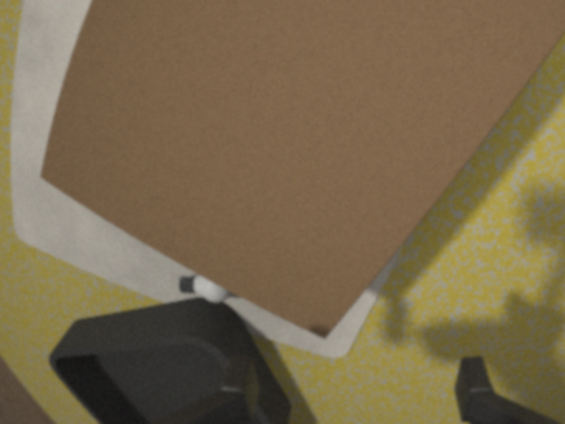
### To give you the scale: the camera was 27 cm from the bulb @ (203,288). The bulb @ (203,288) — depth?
27 cm

